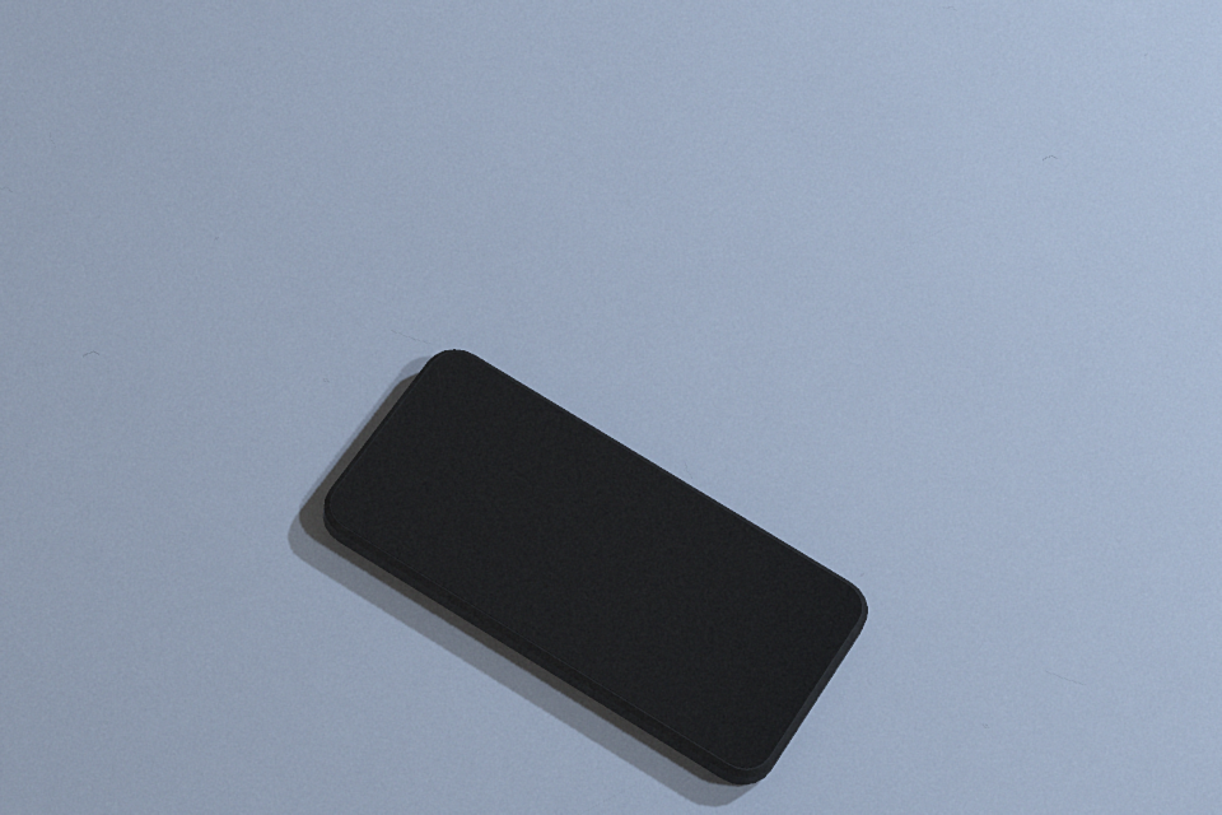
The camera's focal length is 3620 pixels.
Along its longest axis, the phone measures 14 centimetres.
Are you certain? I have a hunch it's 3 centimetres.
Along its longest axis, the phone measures 14 centimetres.
